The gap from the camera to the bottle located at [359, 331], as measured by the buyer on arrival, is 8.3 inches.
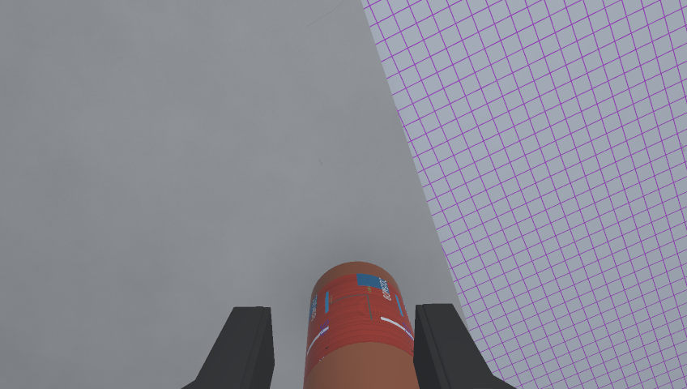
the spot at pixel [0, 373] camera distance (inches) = 11.9
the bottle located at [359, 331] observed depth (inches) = 8.3
